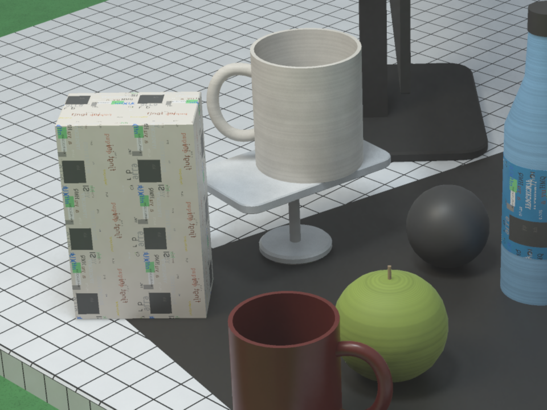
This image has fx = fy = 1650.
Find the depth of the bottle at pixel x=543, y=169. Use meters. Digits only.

1.21

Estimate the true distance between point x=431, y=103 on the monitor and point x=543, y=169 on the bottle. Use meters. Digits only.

0.397

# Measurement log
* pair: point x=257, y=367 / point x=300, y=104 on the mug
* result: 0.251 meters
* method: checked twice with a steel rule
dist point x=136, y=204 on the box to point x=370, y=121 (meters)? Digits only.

0.365

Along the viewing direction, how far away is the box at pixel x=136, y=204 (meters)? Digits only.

1.114

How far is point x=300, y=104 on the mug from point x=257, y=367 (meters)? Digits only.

0.251

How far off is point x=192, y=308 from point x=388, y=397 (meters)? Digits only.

0.215

